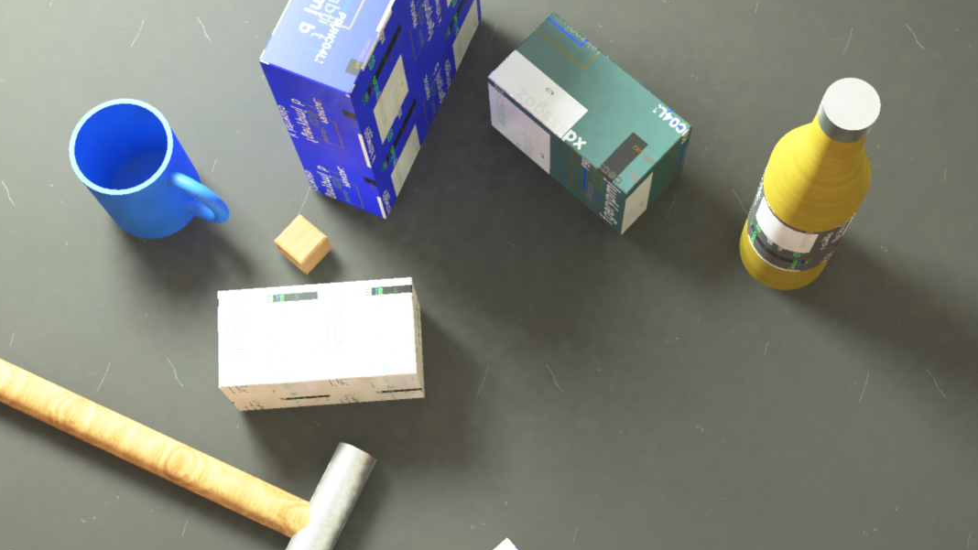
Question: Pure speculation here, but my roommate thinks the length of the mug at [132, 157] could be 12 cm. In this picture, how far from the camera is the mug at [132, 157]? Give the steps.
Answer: Actual size ≈ 9.9 cm
Edge pixels: (93, 108), (179, 229)
Apparent size = √((179 - 93)² + (229 - 108)²) = 148 px
Focal length ≈ 1470 px
Distance from the camera = focal length × actual size / apparent size = 1470 × 9.9 / 148 = 98.3 cm
